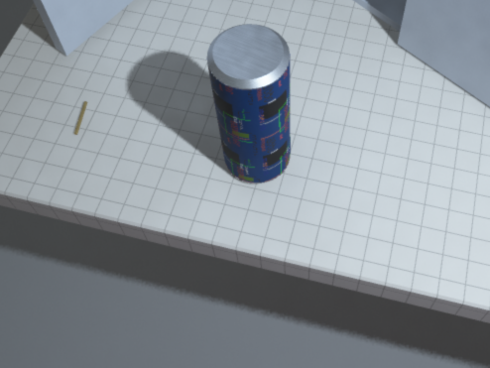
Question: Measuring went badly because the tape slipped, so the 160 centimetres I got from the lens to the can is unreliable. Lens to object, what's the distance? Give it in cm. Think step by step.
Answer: Real size ≈ 5.1 cm
Opposite edges: (215, 104), (290, 102)
Apparent size = √((290 - 215)² + (104 - 102)²) = 75 px
Focal length ≈ 650 px
Distance = focal length · real size / apparent size = 650 · 5.1 / 75 = 44.2 cm
